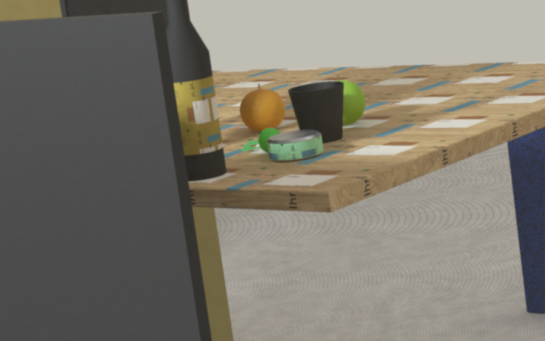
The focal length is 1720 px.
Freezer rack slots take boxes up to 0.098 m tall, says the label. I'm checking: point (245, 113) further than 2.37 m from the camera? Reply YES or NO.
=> YES
